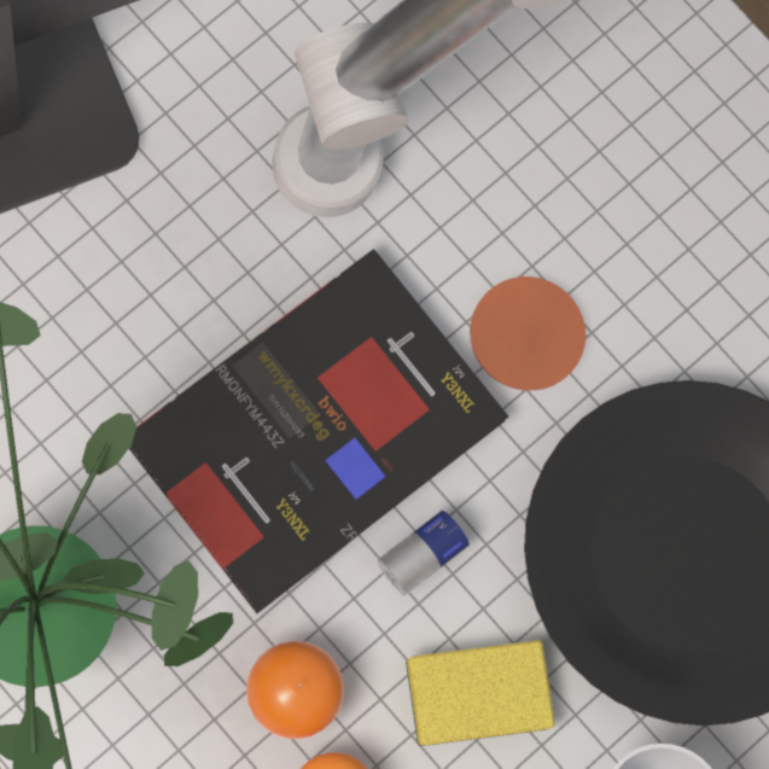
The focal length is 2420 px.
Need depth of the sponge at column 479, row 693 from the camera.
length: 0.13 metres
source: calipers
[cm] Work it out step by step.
Real size: about 13.0 cm, as given
Opposite edges: (412, 701), (548, 684)
Apparent size = sqrt((548 - 412)^2 + (701 - 684)^2) = 137 px
Depth = focal length * real size / apparent size = 2420 * 13.0 / 137 = 229.6 cm
